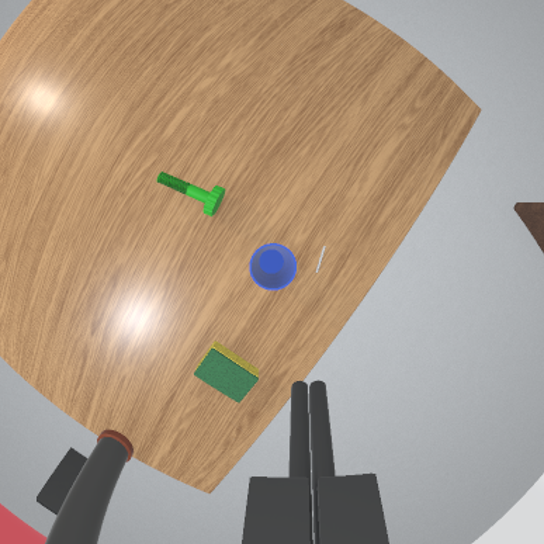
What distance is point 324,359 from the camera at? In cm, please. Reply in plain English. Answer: 148 cm from the camera.
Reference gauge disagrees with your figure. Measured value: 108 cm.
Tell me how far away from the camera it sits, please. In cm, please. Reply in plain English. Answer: According to the information above, 108 cm.
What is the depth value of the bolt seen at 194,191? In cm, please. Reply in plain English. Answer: 31 cm.
